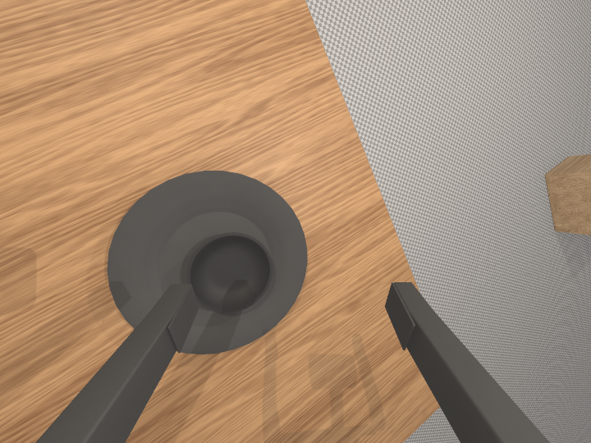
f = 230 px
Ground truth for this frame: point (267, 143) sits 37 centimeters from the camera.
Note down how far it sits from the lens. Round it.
37 centimeters
